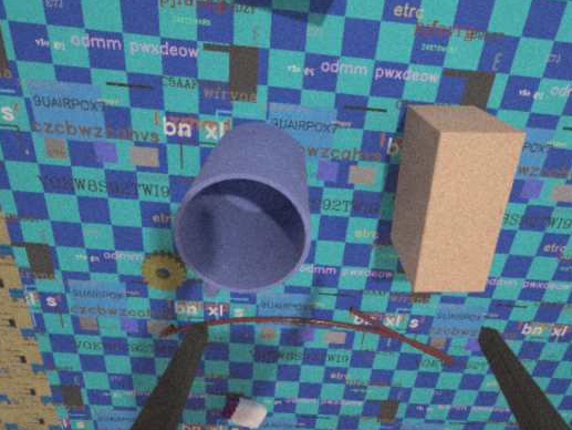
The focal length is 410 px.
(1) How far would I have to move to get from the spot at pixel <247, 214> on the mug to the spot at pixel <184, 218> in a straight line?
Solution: roughly 10.1 cm
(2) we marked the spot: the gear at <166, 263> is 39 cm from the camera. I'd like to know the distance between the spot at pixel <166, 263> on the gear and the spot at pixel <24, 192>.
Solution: roughly 13.4 cm
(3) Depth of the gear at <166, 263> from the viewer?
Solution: 39 cm
